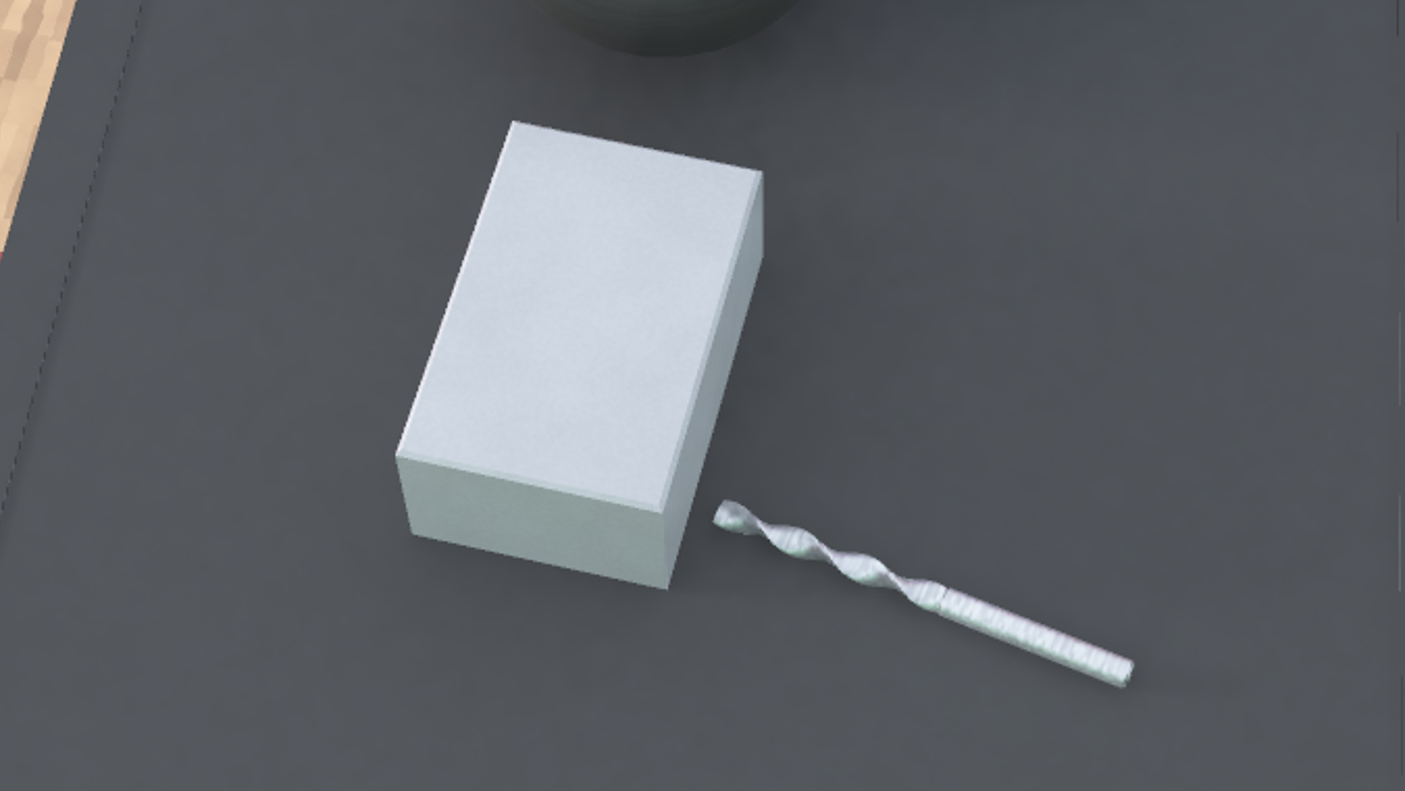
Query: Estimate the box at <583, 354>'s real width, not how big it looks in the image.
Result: The box at <583, 354> measures 0.046 metres across.
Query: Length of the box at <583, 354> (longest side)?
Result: Along its longest axis, the box at <583, 354> measures 0.069 metres.
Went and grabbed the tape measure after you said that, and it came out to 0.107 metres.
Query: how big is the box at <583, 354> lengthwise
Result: The longest visible dimension of the box at <583, 354> is 0.107 metres.
